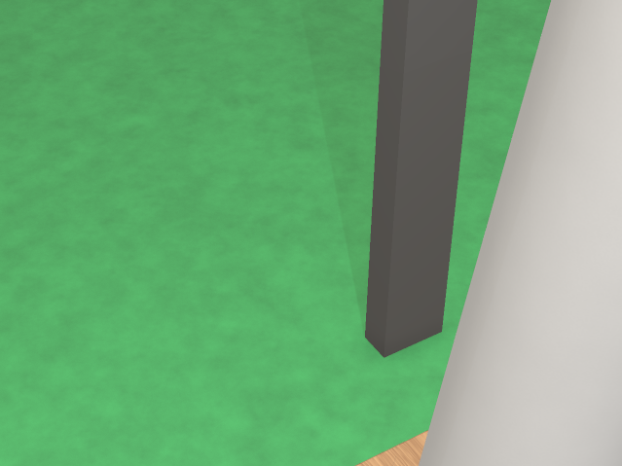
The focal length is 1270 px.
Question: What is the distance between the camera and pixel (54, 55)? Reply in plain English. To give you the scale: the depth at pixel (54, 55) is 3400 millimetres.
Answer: No need to estimate: it's 3400 millimetres.

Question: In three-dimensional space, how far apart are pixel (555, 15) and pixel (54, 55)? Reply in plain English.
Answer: 3084 millimetres

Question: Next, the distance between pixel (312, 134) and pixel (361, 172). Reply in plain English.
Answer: It comes to 192 millimetres.

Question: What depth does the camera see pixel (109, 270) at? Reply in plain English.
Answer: The camera is 2737 millimetres from pixel (109, 270).

